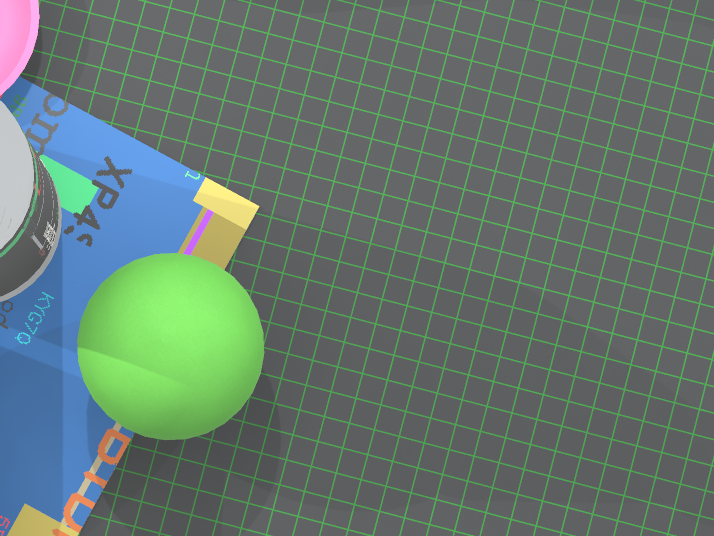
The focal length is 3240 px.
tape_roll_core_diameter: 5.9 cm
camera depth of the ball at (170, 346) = 112.3 cm
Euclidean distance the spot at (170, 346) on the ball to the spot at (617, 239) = 18.1 cm
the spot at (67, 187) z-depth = 119.7 cm
